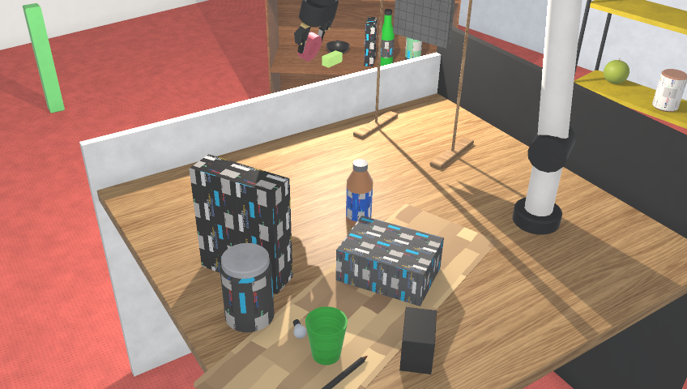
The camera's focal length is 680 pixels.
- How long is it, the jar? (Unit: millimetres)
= 152
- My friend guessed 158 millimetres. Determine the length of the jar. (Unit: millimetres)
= 152
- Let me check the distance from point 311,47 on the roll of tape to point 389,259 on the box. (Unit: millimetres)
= 552
